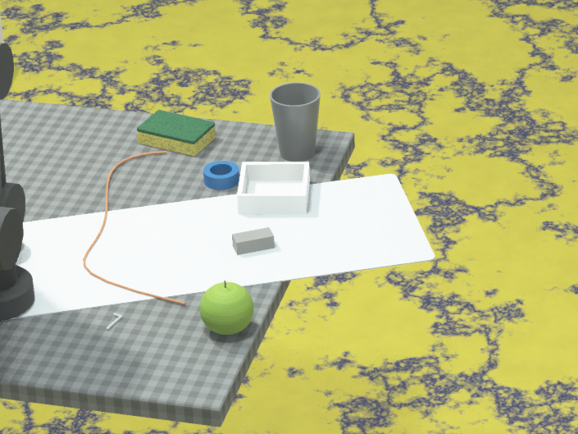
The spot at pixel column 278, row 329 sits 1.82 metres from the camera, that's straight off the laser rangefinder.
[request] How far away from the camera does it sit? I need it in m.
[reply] Depth: 1.82 metres.
